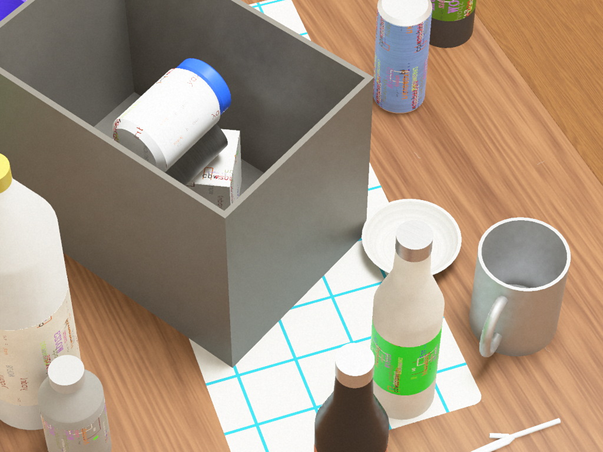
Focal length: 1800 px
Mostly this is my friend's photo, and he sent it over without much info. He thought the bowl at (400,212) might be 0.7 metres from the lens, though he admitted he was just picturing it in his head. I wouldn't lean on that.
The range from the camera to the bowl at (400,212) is 1.73 metres.
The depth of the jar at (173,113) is 1.55 metres.
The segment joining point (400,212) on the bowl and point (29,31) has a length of 0.39 metres.
